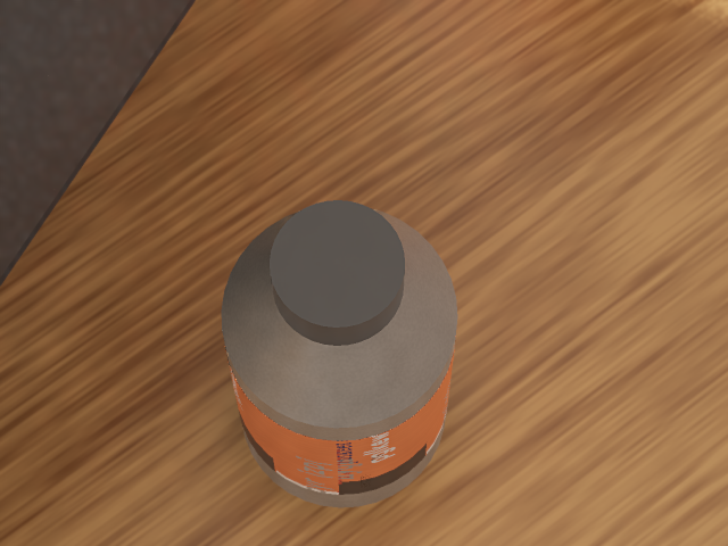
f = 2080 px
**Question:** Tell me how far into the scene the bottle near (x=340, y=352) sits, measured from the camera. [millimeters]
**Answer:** 470 millimetres

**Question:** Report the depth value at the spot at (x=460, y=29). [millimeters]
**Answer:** 607 millimetres

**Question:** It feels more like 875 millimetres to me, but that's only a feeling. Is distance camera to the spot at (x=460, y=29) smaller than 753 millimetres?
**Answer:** yes

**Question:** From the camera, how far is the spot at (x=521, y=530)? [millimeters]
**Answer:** 556 millimetres

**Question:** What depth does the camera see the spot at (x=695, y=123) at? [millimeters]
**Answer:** 596 millimetres

